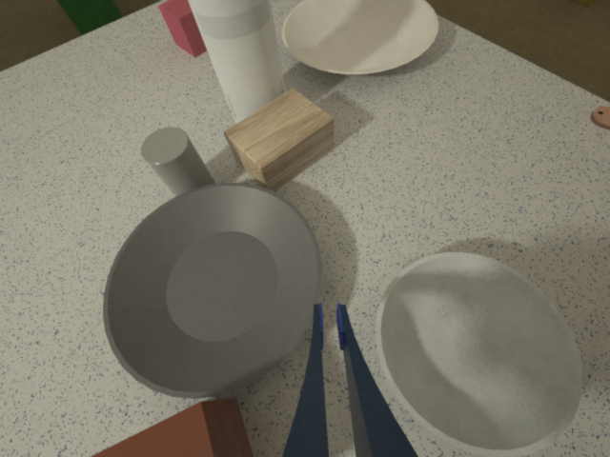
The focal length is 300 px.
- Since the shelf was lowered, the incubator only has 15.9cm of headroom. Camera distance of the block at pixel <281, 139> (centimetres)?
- 22.8cm.
